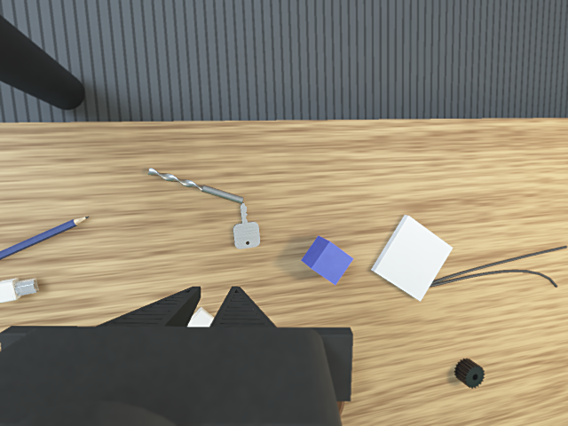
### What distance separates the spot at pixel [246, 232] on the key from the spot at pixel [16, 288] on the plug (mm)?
212 mm.

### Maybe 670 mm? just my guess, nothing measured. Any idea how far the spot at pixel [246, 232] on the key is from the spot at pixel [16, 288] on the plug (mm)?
212 mm.

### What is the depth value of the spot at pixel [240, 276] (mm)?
391 mm.

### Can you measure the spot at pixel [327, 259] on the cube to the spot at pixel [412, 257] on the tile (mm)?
123 mm.

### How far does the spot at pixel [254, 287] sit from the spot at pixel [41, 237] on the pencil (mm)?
207 mm.

